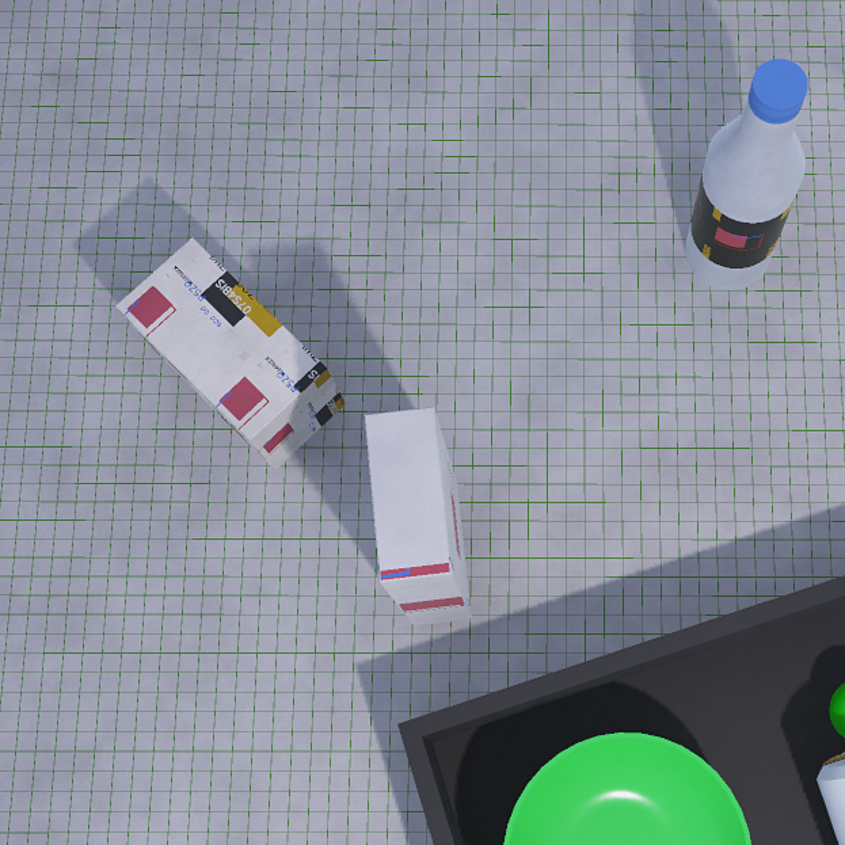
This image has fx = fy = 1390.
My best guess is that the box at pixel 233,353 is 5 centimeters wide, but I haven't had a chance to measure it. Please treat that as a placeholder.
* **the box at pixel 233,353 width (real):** 7 centimeters.
